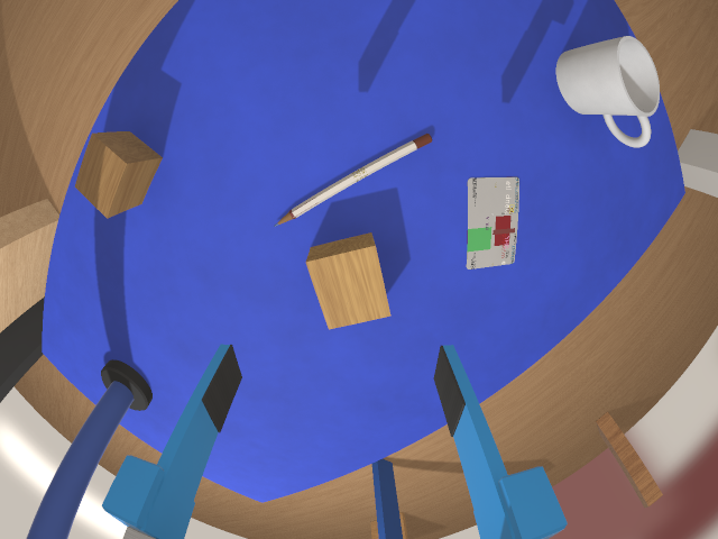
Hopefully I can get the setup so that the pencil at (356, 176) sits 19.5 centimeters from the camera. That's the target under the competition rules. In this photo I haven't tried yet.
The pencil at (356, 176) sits 21.6 centimeters from the camera.
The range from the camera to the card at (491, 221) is 24.2 centimeters.
